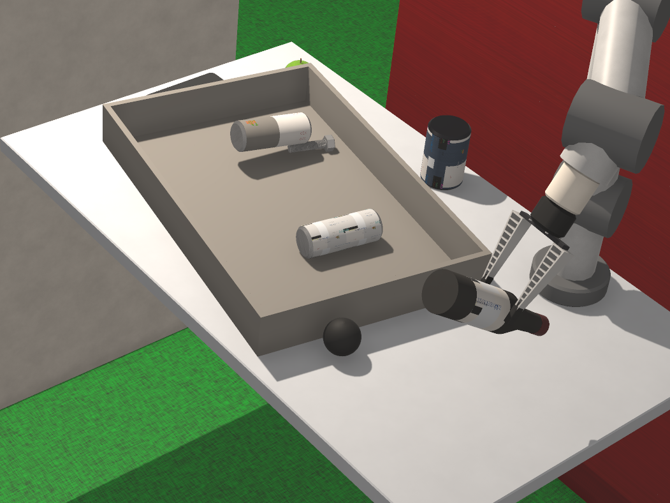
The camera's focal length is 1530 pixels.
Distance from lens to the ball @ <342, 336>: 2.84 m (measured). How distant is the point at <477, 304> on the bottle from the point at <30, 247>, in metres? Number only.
1.71
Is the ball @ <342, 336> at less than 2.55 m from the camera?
no
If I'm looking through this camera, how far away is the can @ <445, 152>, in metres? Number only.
3.28
